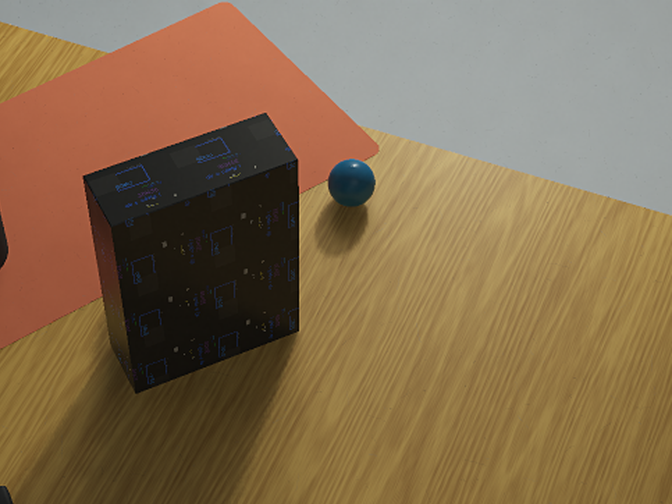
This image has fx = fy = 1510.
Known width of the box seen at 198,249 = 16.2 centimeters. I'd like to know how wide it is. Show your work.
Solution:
True size ≈ 16.2 cm (from the question)
No estimate is needed, so the answer is 16.2 cm.
